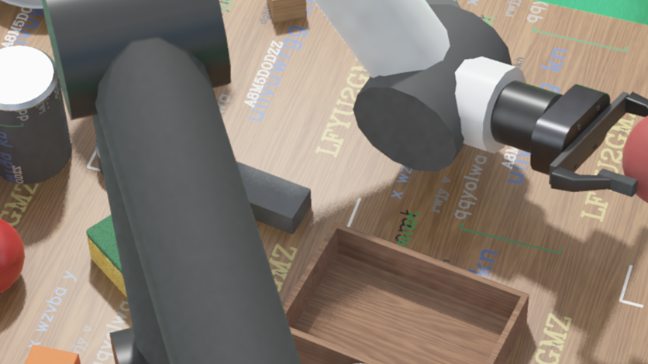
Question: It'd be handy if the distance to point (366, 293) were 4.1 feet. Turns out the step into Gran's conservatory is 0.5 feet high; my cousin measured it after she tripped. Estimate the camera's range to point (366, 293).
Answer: 5.9 feet

